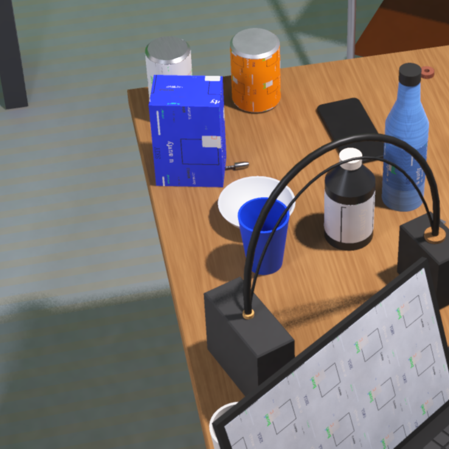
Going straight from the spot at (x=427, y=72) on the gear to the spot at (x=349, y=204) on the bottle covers 0.42 meters.
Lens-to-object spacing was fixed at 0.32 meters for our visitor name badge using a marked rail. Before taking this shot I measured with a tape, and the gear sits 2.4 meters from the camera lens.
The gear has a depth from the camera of 2.4 meters.
